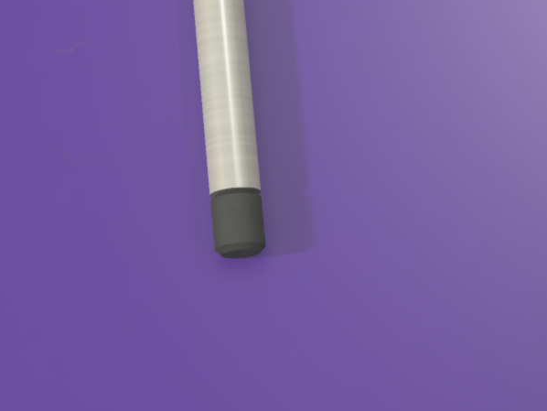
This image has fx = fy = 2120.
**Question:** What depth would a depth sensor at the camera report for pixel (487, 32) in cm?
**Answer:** 35.4 centimeters

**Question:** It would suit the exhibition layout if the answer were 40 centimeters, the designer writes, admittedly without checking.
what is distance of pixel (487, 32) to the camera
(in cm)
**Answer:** 35.4 centimeters

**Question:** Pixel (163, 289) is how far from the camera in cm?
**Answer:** 34.6 centimeters

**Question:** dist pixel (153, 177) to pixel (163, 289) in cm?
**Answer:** 1.9 centimeters

